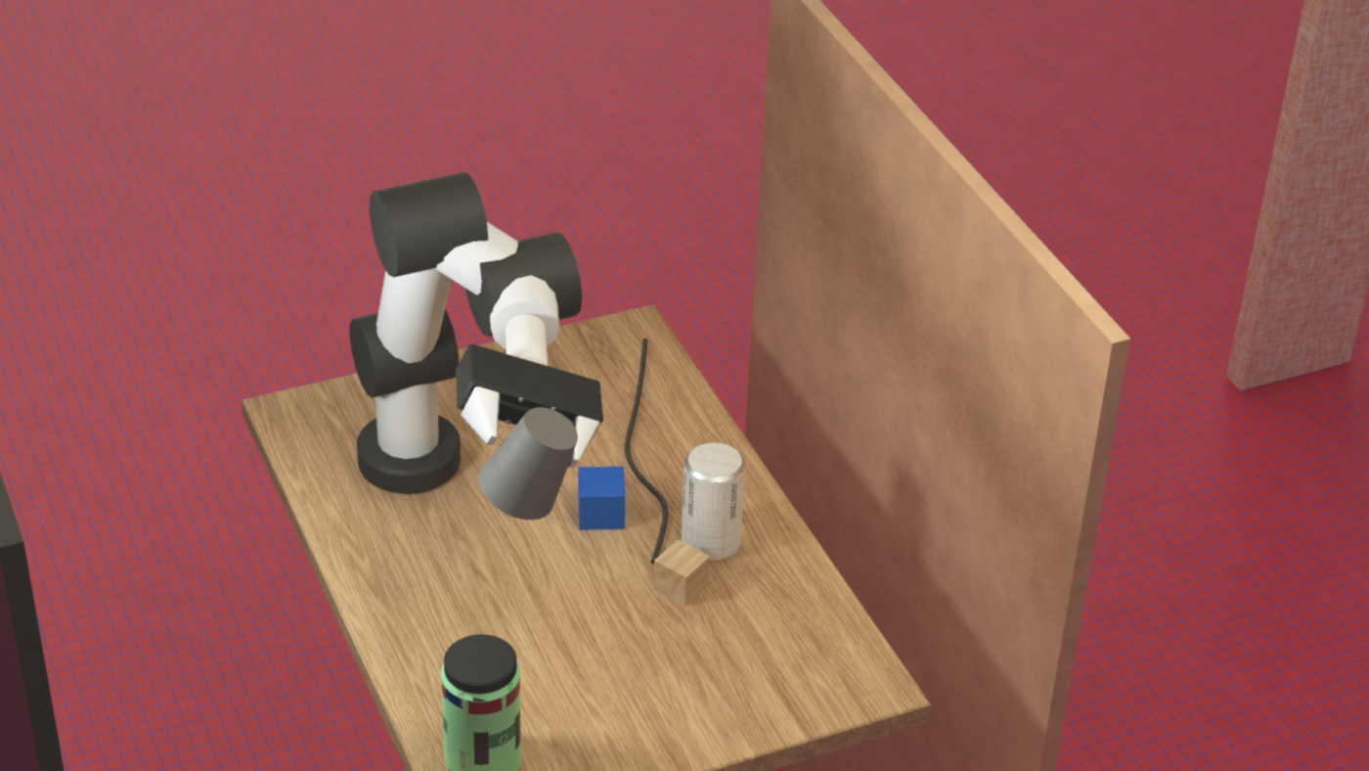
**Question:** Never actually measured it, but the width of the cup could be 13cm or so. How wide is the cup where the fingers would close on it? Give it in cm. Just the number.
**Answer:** 7

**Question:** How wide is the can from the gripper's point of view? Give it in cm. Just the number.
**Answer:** 6

